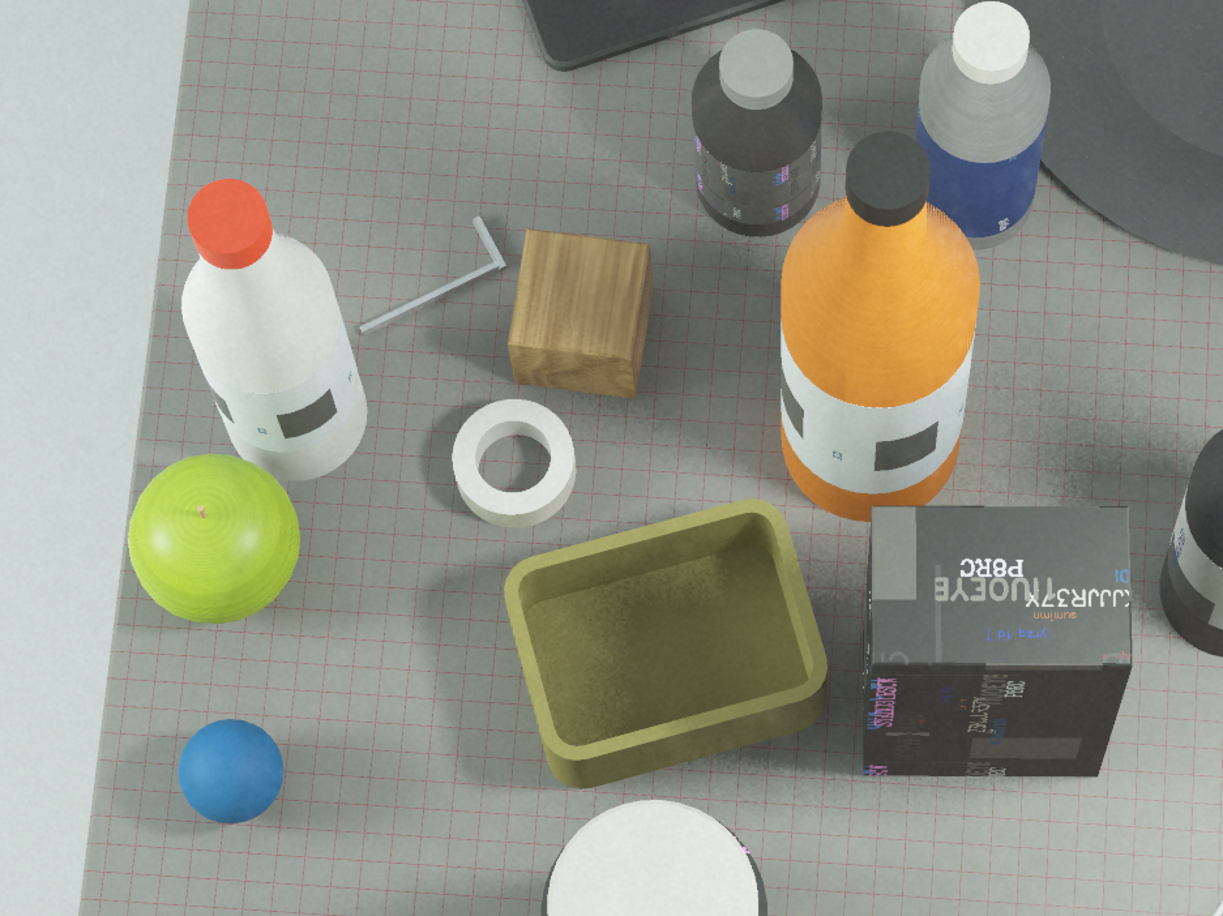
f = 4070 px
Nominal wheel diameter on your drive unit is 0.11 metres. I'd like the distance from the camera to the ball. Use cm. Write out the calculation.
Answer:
True span ≈ 4.2 cm
Opposite edges: (178, 771), (282, 771)
Span in the image = 282 - 178 = 104 px
Depth = focal length × true span / span in the image = 4070 × 4.2 / 104 = 164.4 cm
